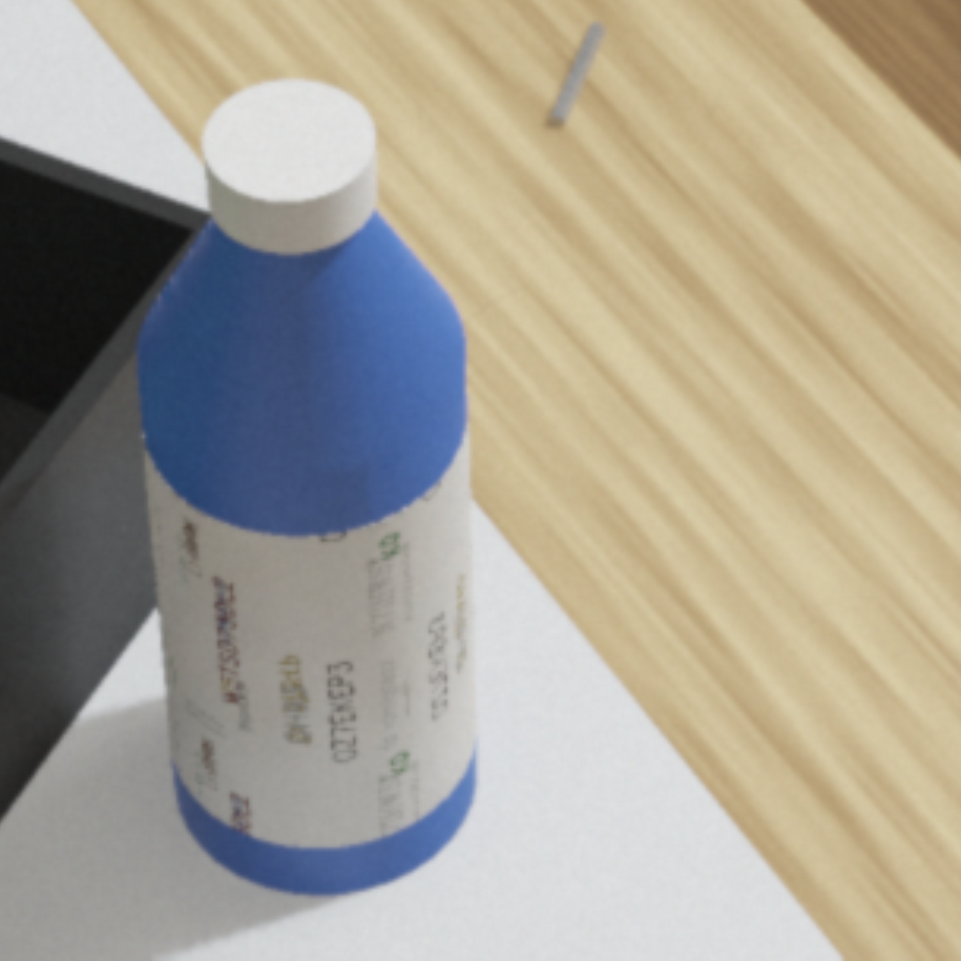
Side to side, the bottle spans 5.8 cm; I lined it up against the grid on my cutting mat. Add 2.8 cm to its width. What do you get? 8.6 cm
